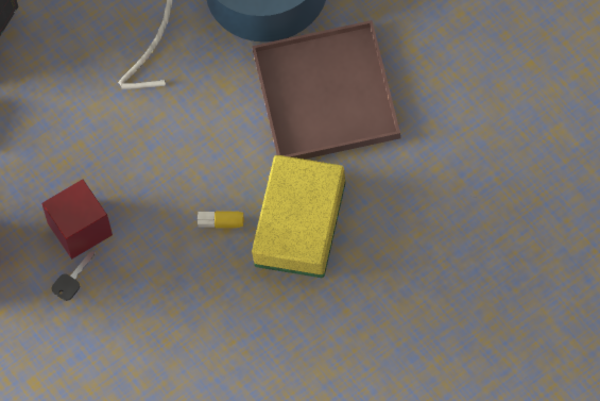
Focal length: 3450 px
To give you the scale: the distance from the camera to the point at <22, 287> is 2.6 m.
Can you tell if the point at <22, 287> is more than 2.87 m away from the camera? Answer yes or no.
no
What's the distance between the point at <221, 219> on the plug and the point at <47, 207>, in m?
roughly 0.13 m
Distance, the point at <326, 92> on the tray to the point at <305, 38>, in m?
roughly 0.05 m
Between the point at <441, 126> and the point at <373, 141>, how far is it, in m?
roughly 0.05 m
